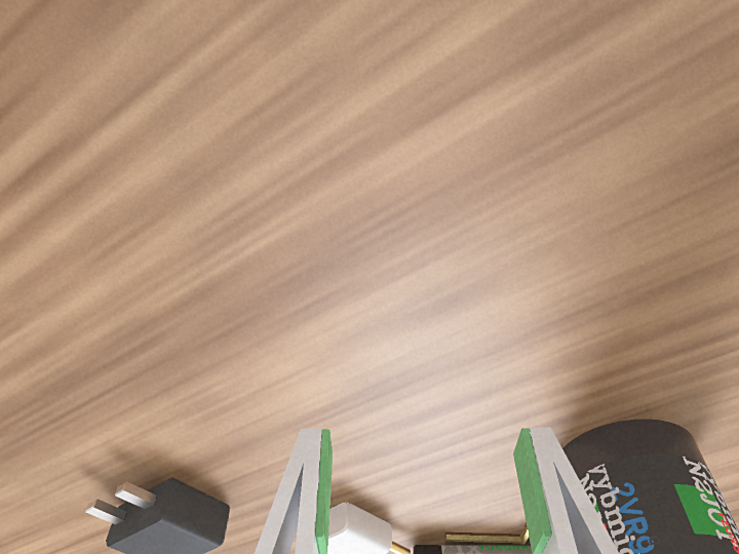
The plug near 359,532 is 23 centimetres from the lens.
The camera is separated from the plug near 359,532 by 23 centimetres.
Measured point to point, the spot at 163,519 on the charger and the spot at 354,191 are 15 centimetres apart.
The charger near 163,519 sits 21 centimetres from the camera.
